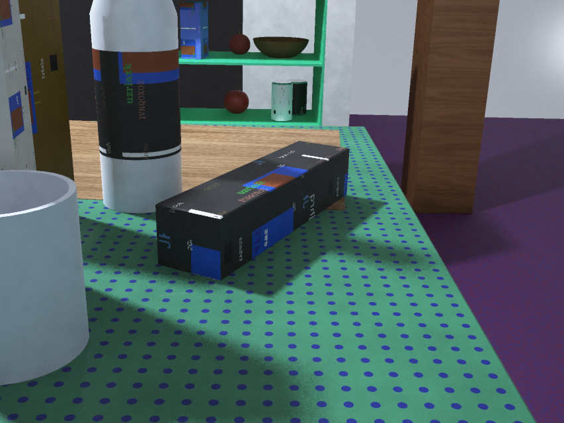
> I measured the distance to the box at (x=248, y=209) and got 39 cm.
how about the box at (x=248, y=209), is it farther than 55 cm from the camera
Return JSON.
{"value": false}
